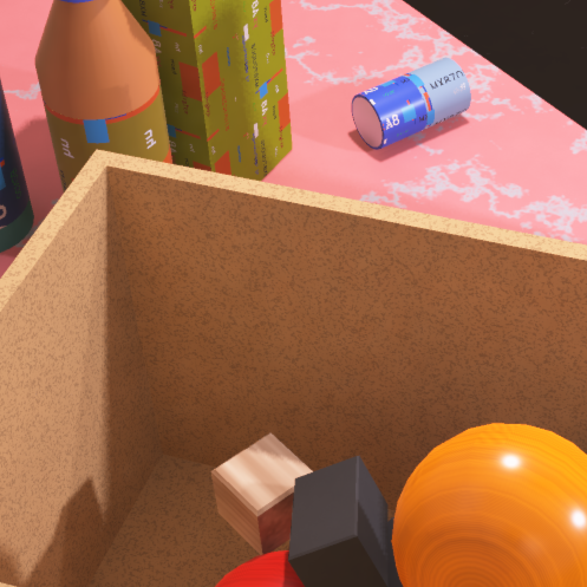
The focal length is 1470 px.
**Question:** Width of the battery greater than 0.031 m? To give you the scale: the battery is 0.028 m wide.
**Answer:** No

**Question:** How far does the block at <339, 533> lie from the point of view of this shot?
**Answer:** 0.438 m

